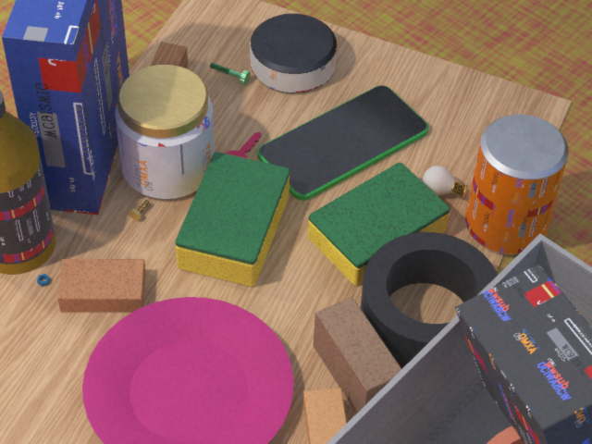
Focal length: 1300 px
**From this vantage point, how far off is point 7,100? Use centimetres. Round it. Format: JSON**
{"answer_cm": 126}

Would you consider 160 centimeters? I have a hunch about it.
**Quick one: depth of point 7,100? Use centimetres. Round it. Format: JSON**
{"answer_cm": 126}

